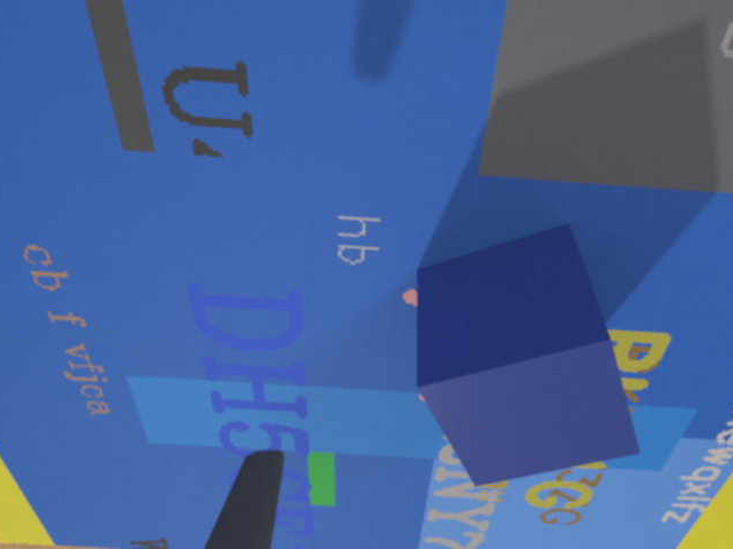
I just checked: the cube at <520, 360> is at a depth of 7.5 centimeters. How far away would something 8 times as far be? 60 centimeters
